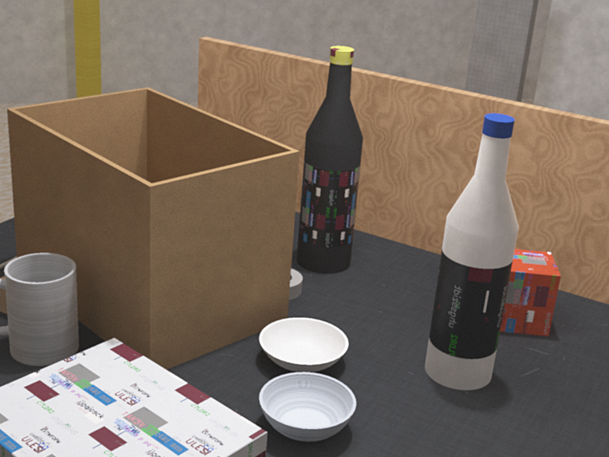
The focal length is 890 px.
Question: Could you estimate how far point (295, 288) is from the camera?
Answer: ~114.6 cm

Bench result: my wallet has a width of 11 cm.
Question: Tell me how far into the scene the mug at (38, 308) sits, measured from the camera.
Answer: ~94.4 cm

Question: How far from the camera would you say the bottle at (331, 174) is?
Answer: ~116.3 cm

